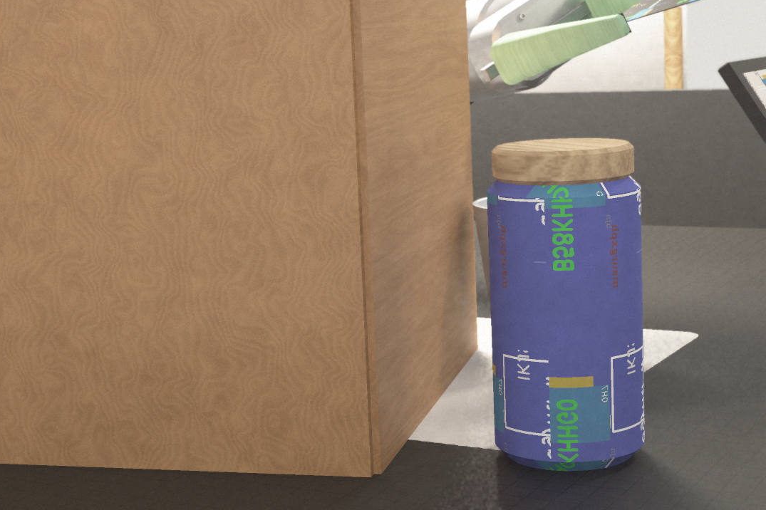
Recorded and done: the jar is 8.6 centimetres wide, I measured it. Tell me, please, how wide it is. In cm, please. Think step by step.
Physical span ≈ 8.6 cm (from the question)
There's nothing to calculate: the width is 8.6 cm.
